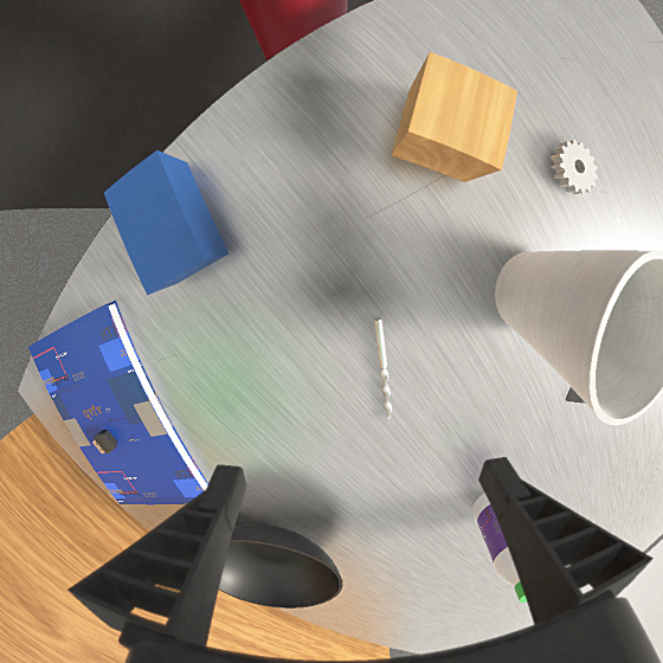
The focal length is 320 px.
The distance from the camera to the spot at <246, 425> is 8.6 inches.
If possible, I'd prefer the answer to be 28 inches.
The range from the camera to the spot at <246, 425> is 8.6 inches.
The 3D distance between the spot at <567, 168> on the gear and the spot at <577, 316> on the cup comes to 5 inches.
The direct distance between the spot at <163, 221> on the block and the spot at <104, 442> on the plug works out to 7.6 inches.
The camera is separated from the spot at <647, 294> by 4 inches.
